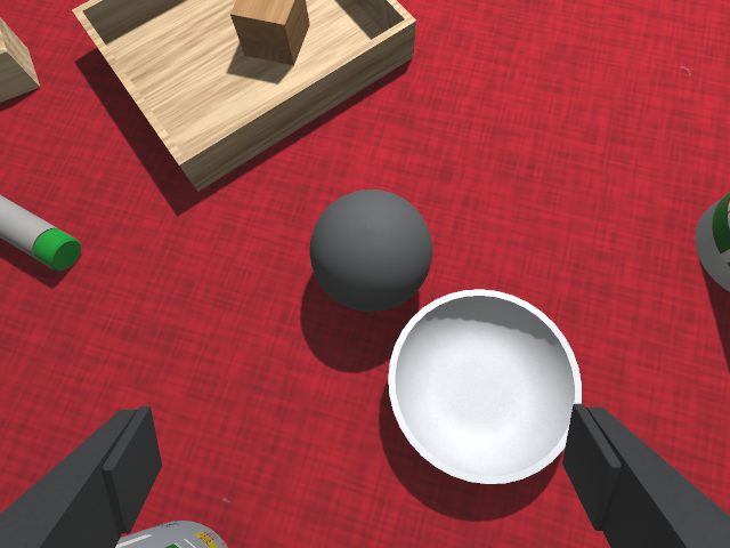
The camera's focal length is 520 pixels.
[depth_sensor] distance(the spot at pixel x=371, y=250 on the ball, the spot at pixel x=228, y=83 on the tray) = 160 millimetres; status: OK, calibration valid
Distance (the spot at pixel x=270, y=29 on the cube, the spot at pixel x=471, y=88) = 118 millimetres
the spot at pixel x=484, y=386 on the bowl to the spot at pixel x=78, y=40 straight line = 316 millimetres
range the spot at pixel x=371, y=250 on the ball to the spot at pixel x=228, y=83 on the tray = 160 millimetres
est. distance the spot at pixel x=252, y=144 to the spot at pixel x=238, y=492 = 176 millimetres
